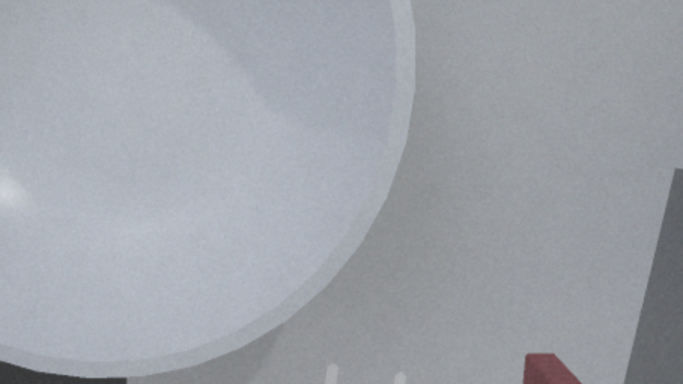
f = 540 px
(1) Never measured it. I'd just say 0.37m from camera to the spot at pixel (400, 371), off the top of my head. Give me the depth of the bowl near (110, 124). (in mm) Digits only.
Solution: 109
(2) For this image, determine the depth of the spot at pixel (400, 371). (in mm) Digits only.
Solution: 126
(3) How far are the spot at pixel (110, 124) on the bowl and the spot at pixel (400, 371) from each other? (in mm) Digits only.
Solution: 85
